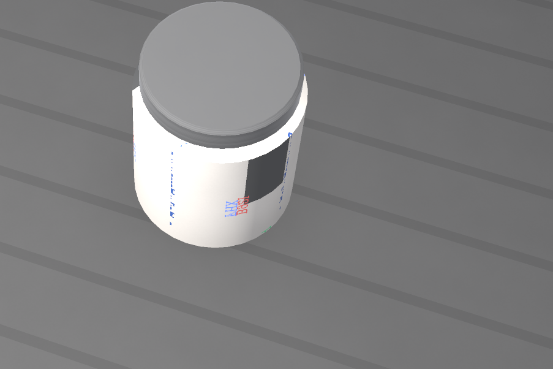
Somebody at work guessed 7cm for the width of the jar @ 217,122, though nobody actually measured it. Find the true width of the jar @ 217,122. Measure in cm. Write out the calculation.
Distance from the camera ≈ 61.3 cm
Edge pixels: (133, 124), (303, 124)
Apparent size = 303 - 133 = 170 px
Focal length ≈ 1310 px
True size = distance from the camera × apparent size / focal length = 61.3 × 170 / 1310 = 8.0 cm
